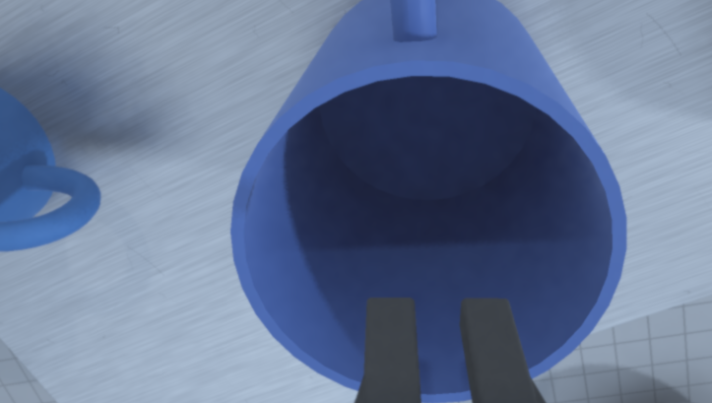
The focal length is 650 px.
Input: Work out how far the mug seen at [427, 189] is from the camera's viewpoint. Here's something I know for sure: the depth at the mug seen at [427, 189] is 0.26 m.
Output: 0.26 m
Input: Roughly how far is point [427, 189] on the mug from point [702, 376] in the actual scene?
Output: 0.16 m
